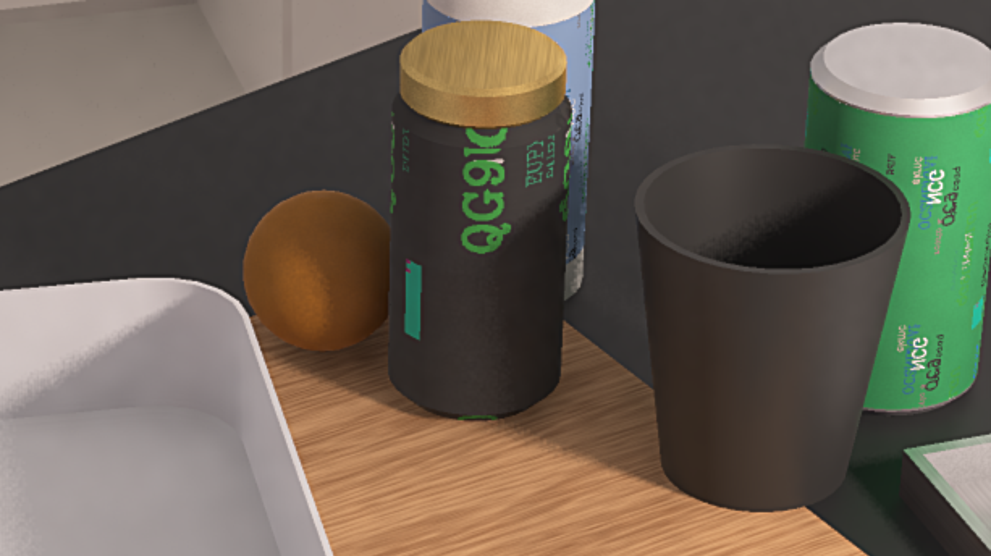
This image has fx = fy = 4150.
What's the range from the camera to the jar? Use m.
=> 1.39
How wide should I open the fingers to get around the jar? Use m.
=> 0.06
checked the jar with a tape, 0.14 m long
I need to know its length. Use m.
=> 0.14
